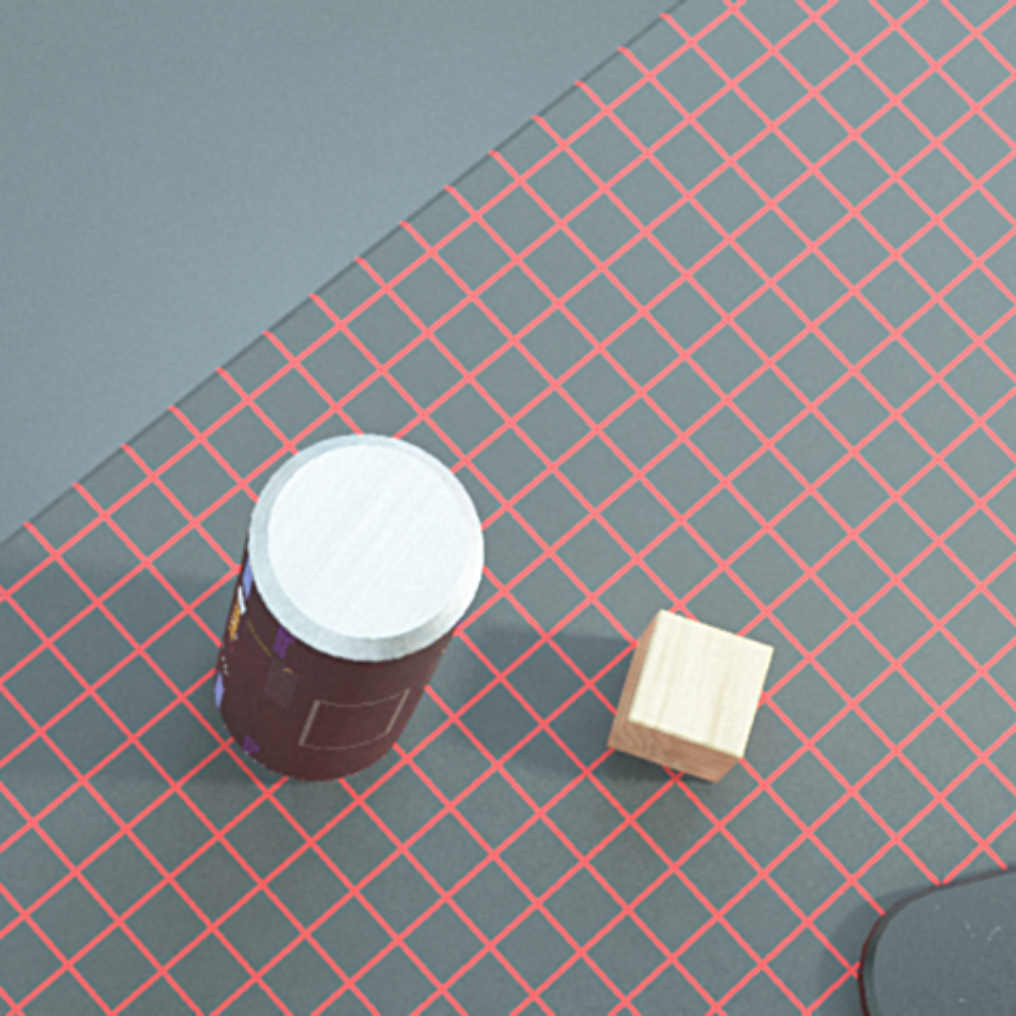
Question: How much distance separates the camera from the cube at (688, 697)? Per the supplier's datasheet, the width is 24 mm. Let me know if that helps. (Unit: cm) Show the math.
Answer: Actual span: about 2.4 cm (given)
Edges: (627, 675), (751, 717)
Span in the image = sqrt((751 - 627)^2 + (717 - 675)^2) = 131 px
Focal length: about 3100 px
Distance from the camera = focal length * actual span / span in the image = 3100 * 2.4 / 131 = 56.8 cm
